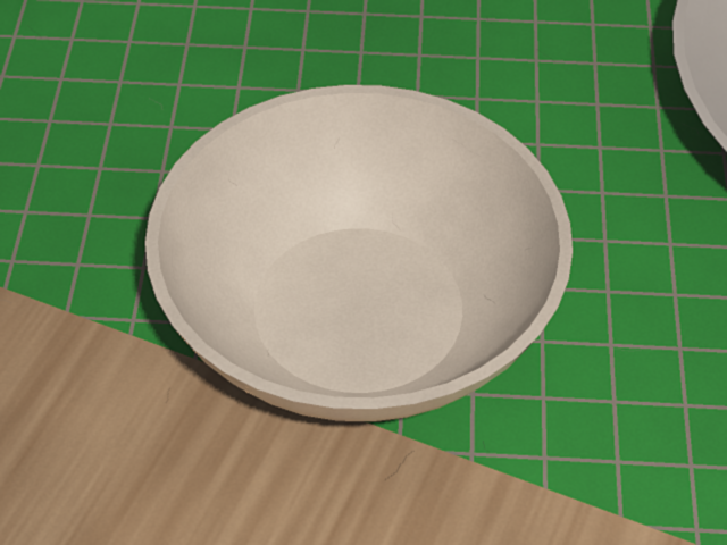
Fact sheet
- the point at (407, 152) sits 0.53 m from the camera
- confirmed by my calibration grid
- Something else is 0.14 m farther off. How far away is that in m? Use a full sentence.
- It works out to 0.67 m.
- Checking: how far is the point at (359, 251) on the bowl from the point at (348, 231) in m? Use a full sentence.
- Measured in 3D, the distance from the point at (359, 251) on the bowl to the point at (348, 231) is 0.01 m.
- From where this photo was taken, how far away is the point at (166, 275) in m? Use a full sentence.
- The range from the camera to the point at (166, 275) is 0.476 m.
